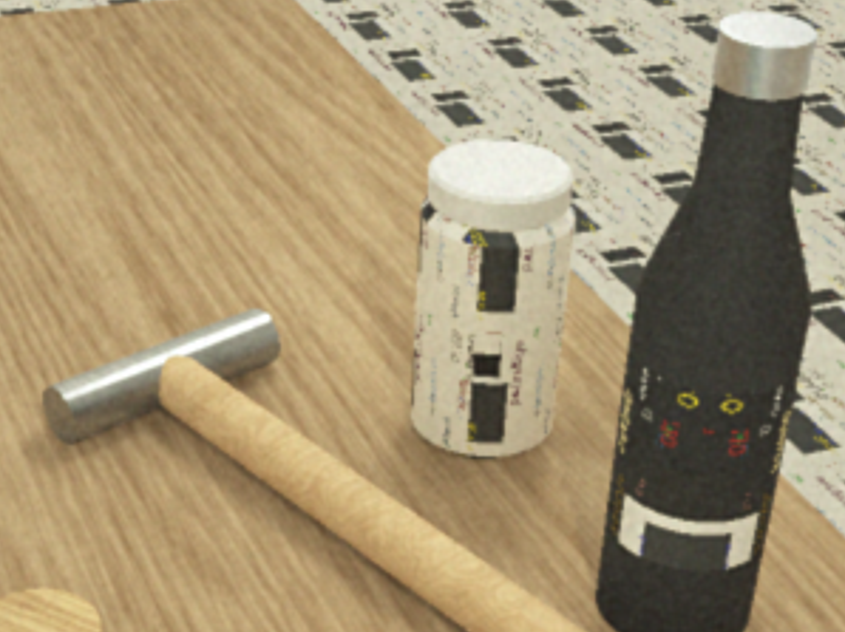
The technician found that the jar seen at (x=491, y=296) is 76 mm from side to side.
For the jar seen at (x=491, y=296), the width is 76 mm.
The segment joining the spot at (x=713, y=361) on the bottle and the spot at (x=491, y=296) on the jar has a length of 178 mm.
